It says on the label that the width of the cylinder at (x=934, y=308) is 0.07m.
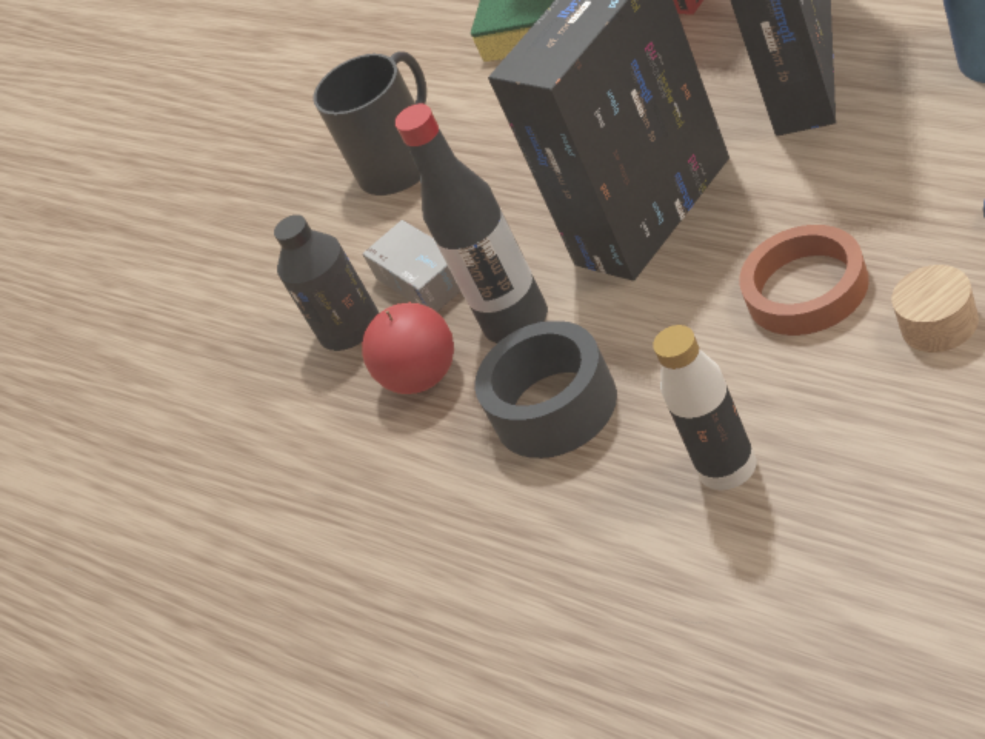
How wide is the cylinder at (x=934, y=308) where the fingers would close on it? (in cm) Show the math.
True size ≈ 7.0 cm, as given
No estimate is needed, so the answer is 7.0 cm.
